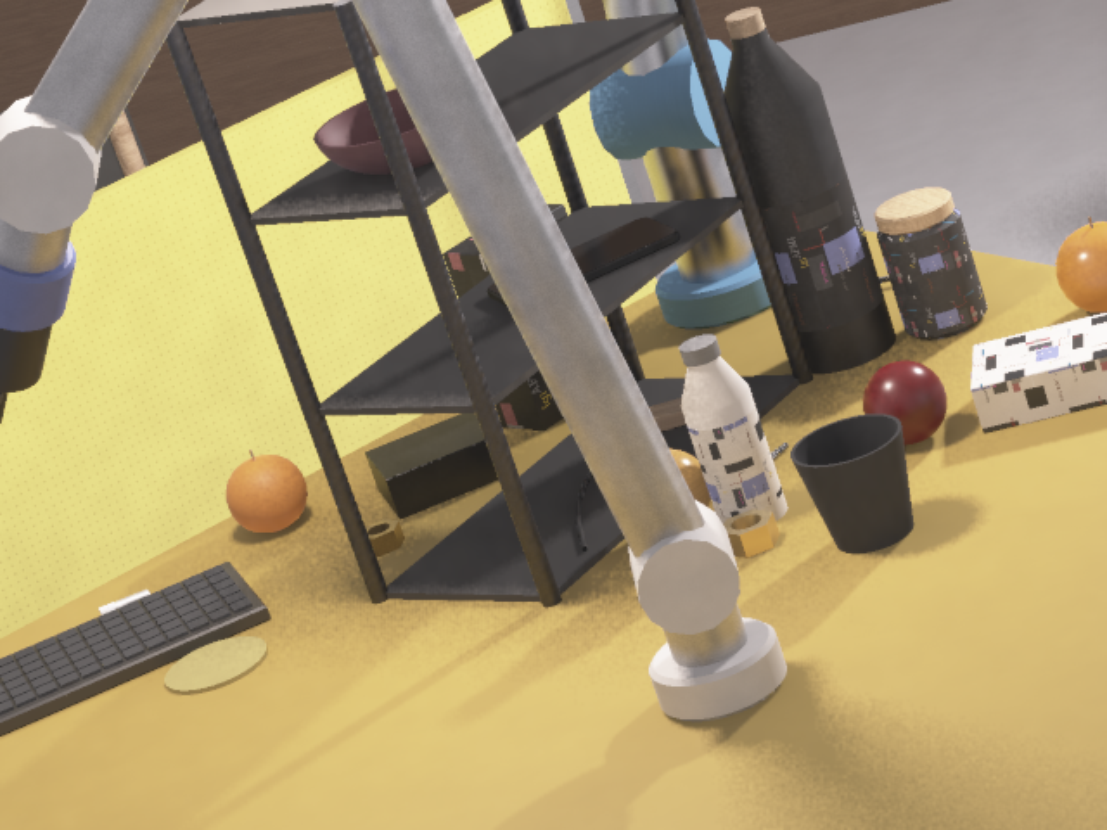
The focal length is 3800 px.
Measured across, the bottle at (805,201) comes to 0.08 meters.
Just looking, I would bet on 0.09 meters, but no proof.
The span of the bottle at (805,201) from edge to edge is 0.08 meters.
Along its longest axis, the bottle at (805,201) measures 0.32 meters.
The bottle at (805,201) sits 3.15 meters from the camera.
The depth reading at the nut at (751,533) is 2.91 meters.
